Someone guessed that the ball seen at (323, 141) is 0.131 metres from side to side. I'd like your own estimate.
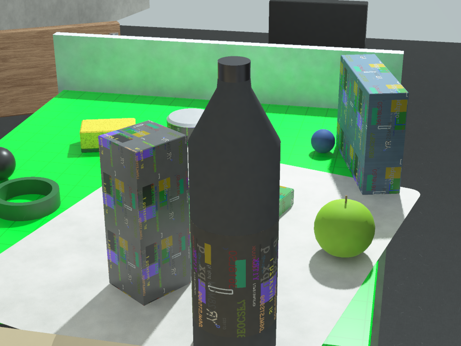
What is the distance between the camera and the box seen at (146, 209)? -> 0.877 metres
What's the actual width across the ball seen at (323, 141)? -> 0.039 metres
